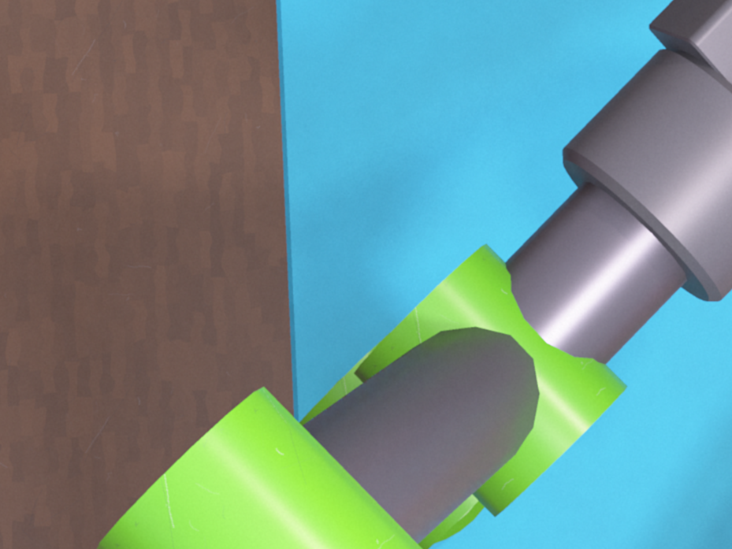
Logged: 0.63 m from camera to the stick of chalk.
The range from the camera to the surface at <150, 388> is 2.04 m.
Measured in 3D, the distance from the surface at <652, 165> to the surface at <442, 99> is 0.33 m.
